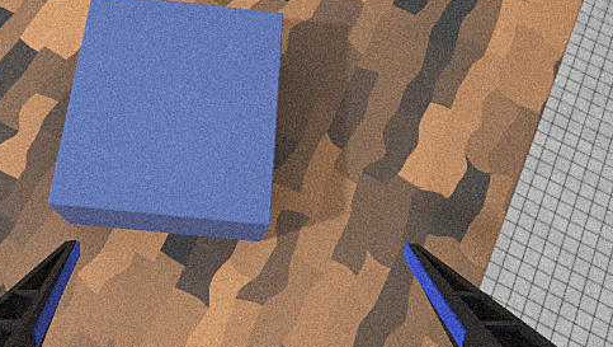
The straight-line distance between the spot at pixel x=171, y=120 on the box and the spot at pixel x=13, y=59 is 5.2 inches.
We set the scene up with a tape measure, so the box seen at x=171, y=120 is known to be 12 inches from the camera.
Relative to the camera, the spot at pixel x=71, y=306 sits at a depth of 12.5 inches.
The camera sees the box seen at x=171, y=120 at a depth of 12 inches.
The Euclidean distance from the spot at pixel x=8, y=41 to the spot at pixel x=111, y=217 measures 6.2 inches.
